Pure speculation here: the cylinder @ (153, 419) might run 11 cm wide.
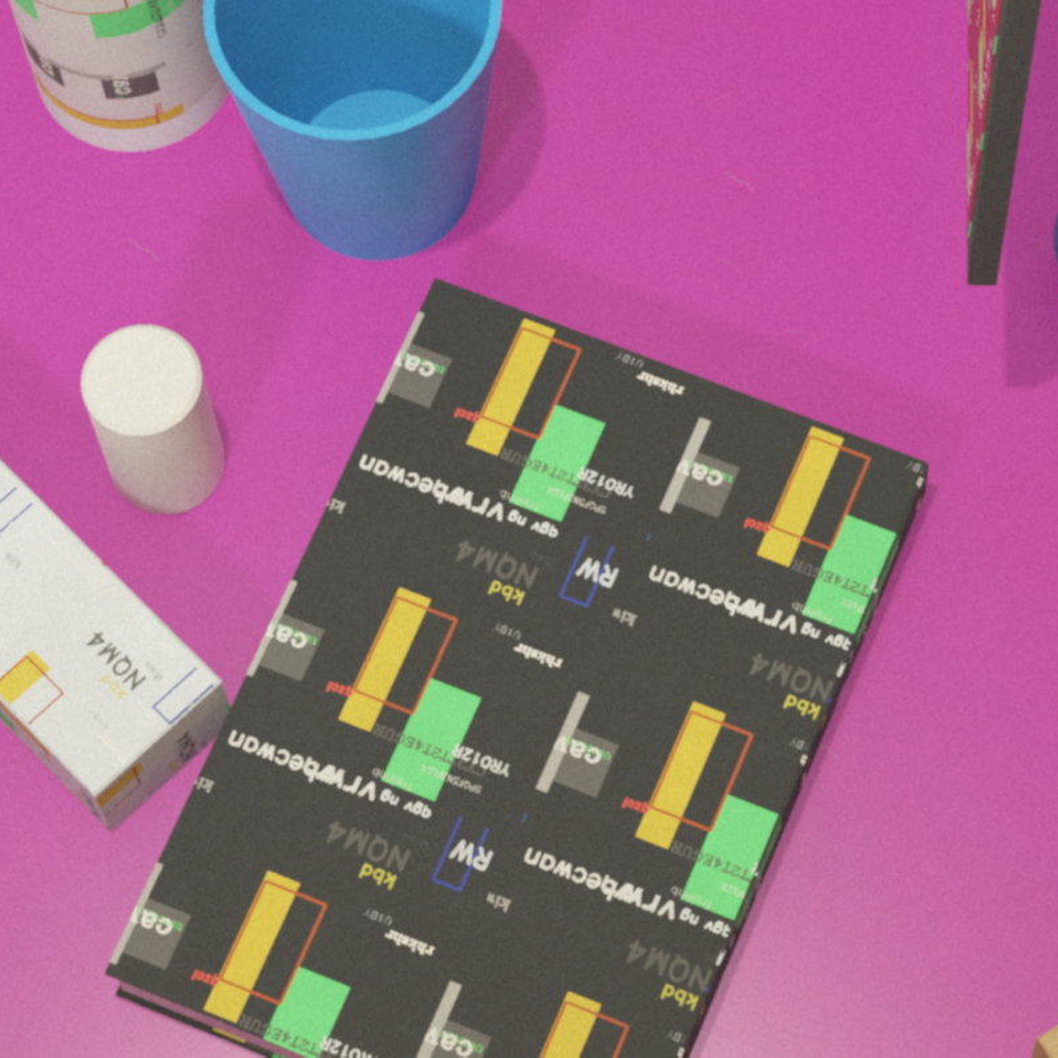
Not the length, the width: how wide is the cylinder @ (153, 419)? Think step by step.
Depth ≈ 115.9 cm
Opposite edges: (98, 438), (209, 401)
Apparent span = √((209 - 98)² + (438 - 401)²) = 117 px
Focal length ≈ 4150 px
Physical span = depth · apparent span / focal length = 115.9 · 117 / 4150 = 3.3 cm
